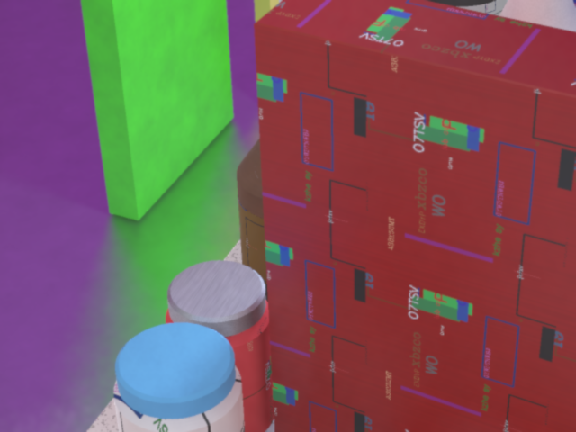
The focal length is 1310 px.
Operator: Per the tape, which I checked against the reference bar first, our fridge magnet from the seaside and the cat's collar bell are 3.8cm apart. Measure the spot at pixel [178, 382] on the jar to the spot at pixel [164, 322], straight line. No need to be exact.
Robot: 126cm
